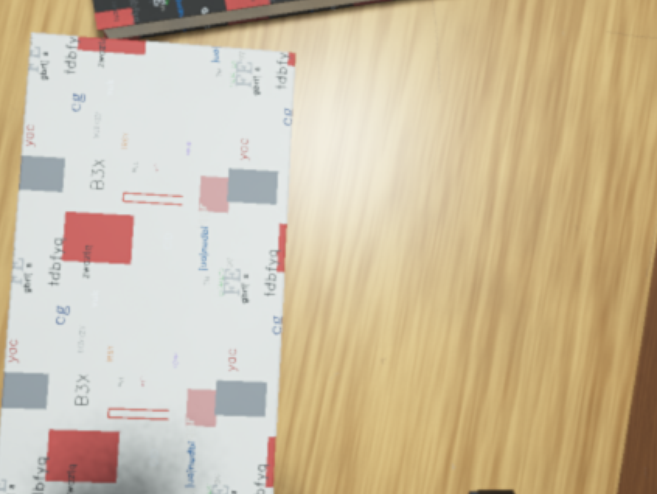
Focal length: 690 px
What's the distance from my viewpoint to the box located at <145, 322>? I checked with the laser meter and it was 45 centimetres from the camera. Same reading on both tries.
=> 45 centimetres
